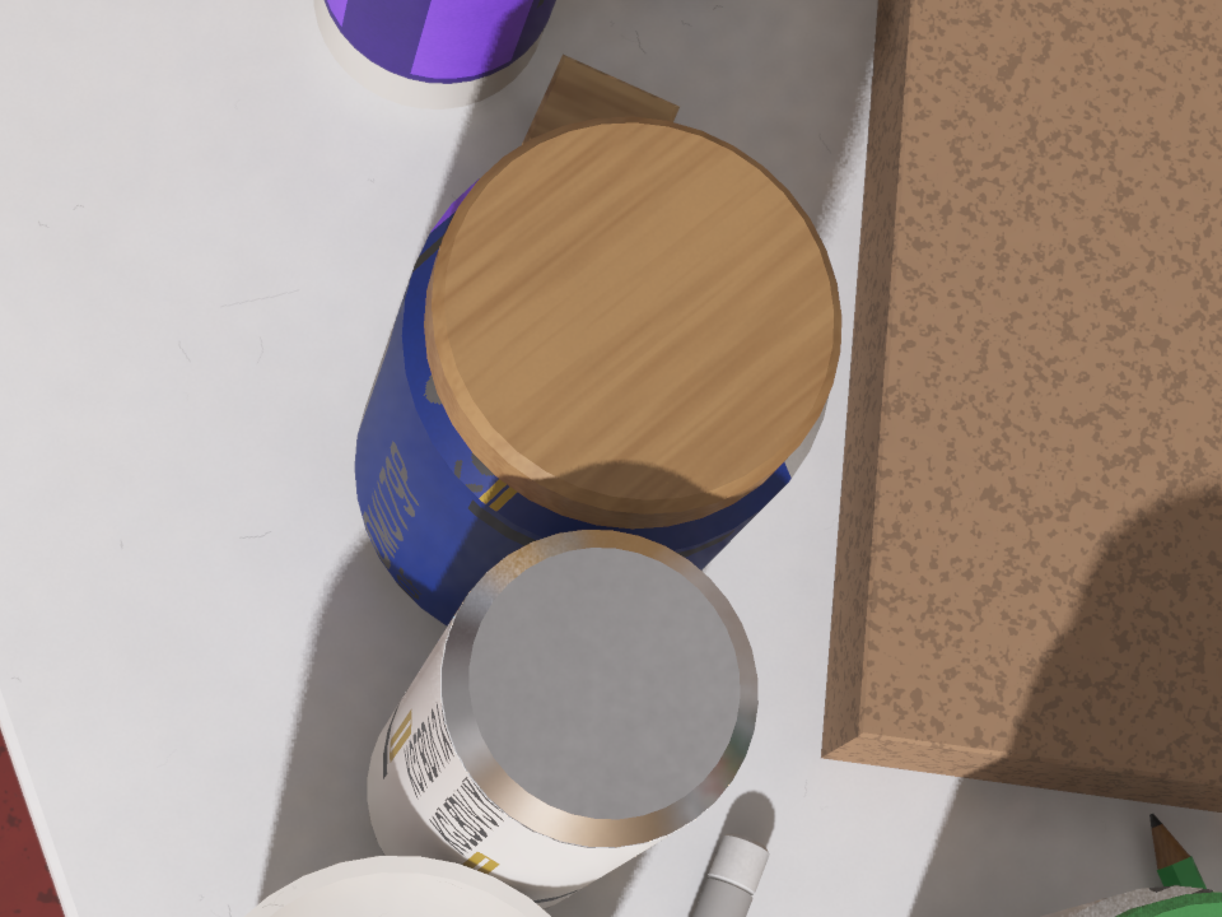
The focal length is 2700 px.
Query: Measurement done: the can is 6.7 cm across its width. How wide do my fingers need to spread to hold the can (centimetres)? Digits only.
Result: 6.7
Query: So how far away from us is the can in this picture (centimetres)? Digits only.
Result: 57.8
